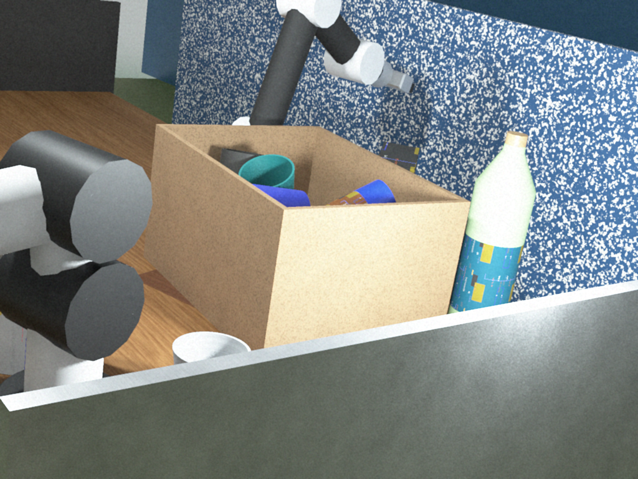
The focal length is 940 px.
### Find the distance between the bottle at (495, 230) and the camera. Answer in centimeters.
approx. 133.8 centimetres

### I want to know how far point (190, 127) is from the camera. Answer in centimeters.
approx. 147.1 centimetres

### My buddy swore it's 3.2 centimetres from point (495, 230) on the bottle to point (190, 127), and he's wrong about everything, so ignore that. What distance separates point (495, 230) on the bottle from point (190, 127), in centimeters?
approx. 49.8 centimetres

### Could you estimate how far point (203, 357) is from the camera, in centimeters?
approx. 111.9 centimetres

